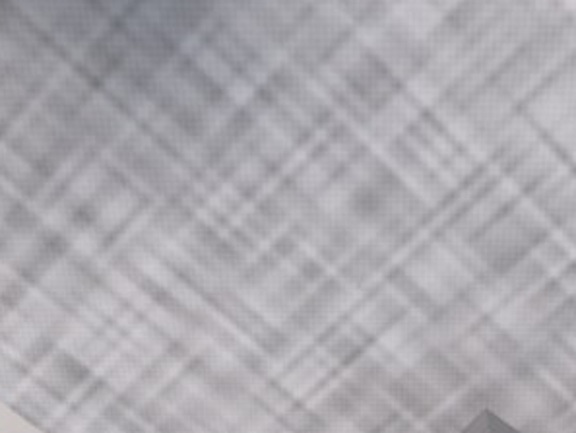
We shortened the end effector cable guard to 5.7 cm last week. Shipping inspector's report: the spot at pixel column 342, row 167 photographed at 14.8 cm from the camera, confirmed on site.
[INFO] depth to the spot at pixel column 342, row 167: 14.8 cm
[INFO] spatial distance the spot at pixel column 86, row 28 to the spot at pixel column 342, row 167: 4.7 cm
